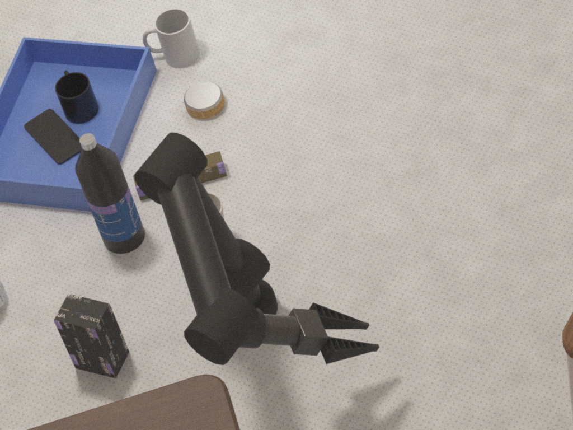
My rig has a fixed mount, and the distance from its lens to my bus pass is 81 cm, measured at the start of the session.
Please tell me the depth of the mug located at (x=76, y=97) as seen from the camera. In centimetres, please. 413
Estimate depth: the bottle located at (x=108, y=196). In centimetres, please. 381
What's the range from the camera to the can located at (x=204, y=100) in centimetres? 413
